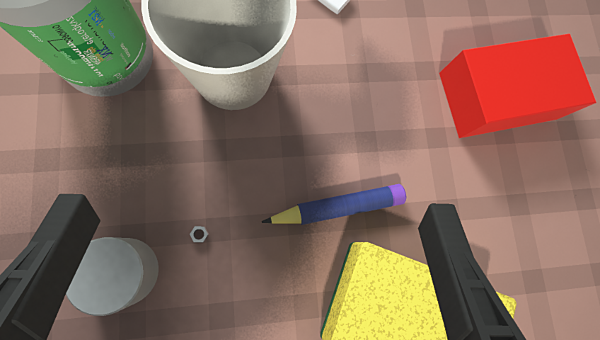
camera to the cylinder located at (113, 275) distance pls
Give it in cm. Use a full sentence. The camera depth at the cylinder located at (113, 275) is 18.8 cm.
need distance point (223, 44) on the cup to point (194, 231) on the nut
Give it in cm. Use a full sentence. A string stretched from point (223, 44) on the cup to point (194, 231) on the nut would measure 13 cm.
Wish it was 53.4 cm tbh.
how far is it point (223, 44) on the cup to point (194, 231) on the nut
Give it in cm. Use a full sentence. Between point (223, 44) on the cup and point (194, 231) on the nut, the distance is 13 cm.
